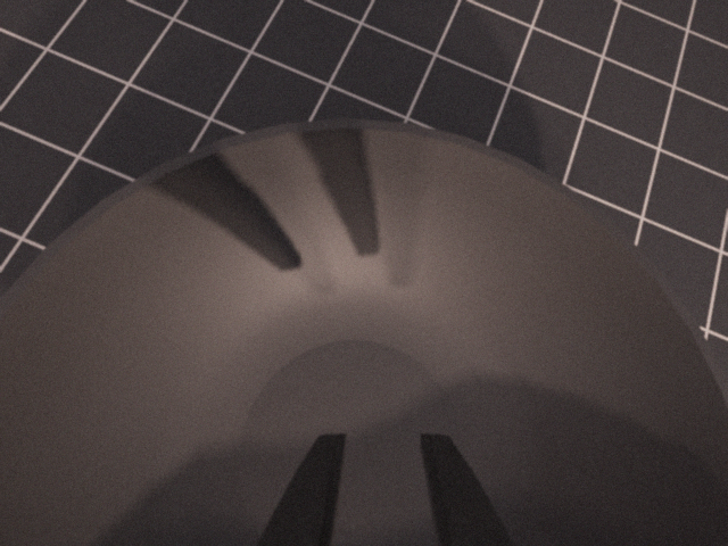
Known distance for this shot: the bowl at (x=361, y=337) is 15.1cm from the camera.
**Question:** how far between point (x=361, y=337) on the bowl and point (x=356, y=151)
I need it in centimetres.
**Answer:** 6.7cm.

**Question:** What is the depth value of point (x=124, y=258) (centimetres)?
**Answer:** 11.1cm.

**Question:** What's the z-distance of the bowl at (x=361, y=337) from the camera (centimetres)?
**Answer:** 15.1cm.

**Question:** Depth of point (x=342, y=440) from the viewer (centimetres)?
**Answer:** 10.1cm.

